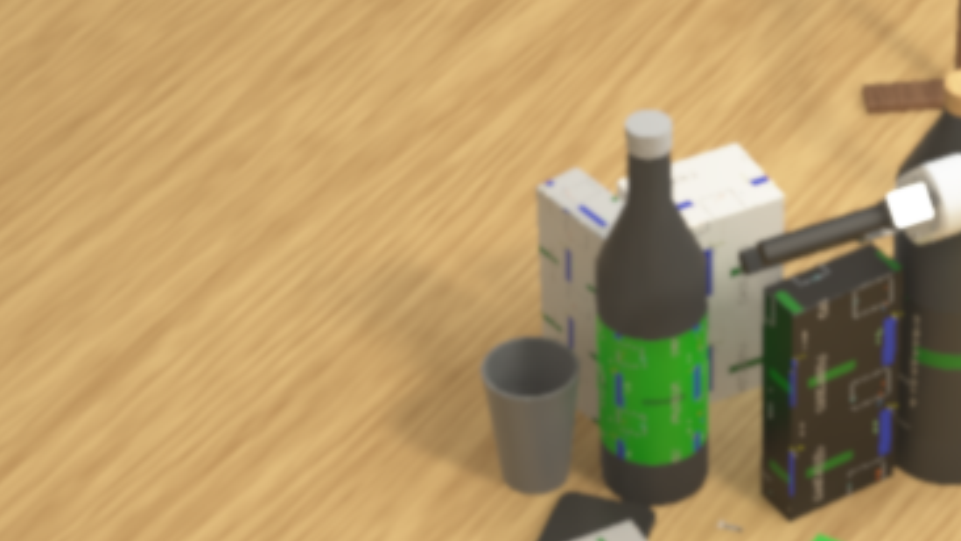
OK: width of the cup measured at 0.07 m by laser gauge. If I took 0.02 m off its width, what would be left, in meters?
0.05 m
